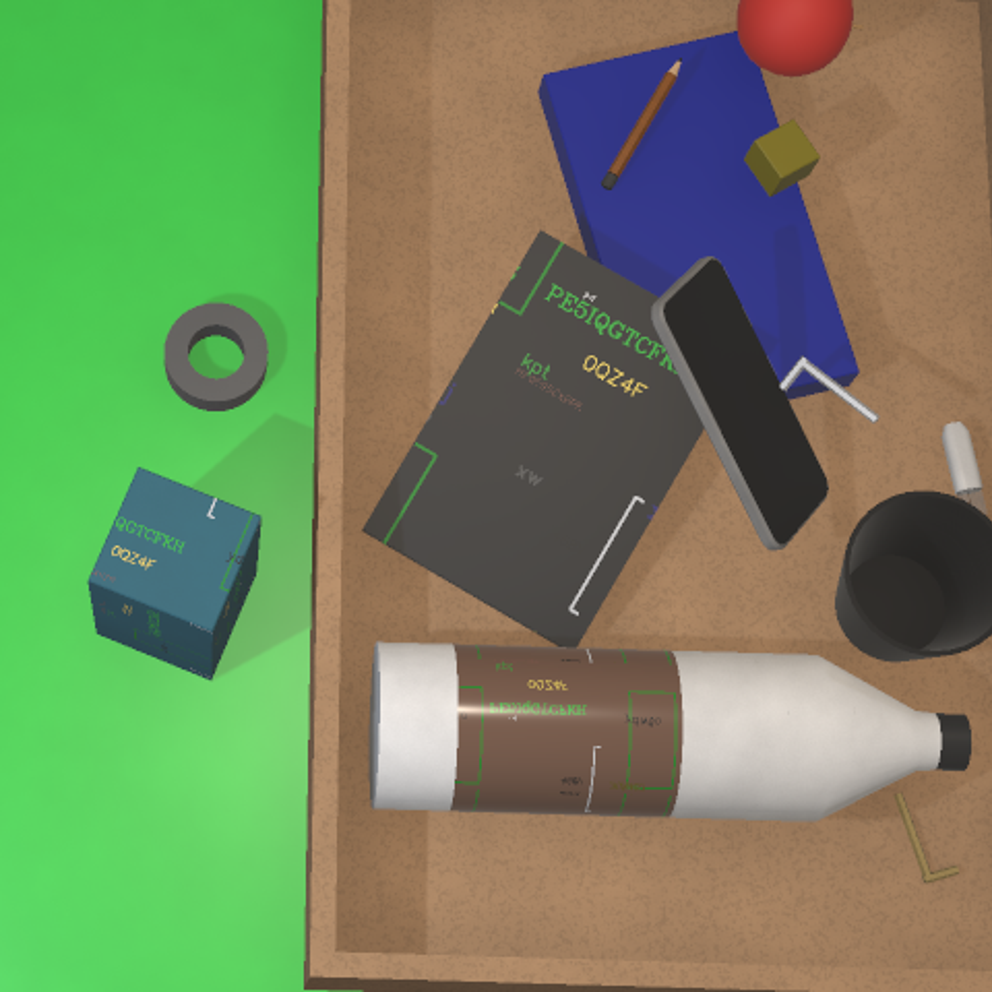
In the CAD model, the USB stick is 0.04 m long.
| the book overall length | 0.19 m |
